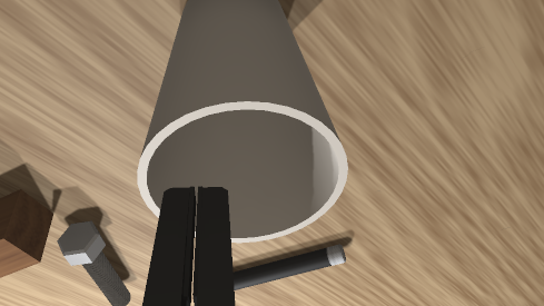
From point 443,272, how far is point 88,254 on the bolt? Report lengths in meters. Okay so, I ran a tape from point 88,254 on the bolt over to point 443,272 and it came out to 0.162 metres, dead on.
0.162 metres
